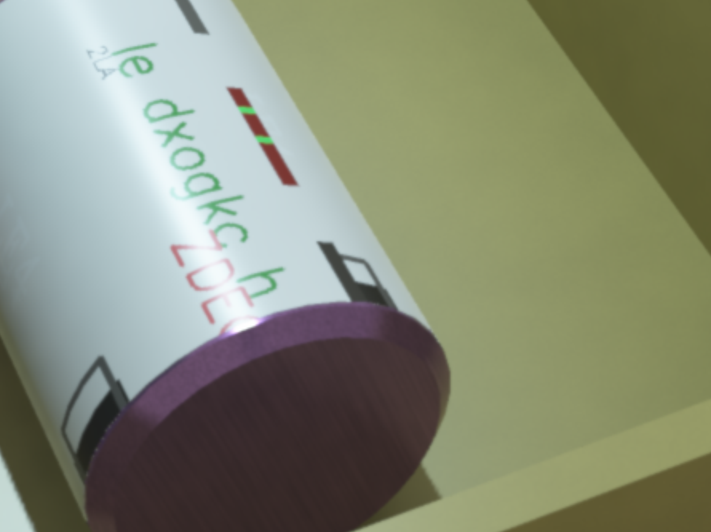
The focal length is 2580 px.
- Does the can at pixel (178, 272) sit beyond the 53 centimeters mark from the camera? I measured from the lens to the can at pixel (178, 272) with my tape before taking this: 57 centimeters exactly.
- Yes.
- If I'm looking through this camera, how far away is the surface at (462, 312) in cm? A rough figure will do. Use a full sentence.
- Along the camera's viewing axis, the surface at (462, 312) is 68 centimeters out.
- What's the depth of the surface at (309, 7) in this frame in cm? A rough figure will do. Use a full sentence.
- In camera coordinates, the surface at (309, 7) has a depth of 76 centimeters.
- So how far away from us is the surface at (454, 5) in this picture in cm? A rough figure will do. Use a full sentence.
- The z-distance from the camera to the surface at (454, 5) is 76 centimeters.
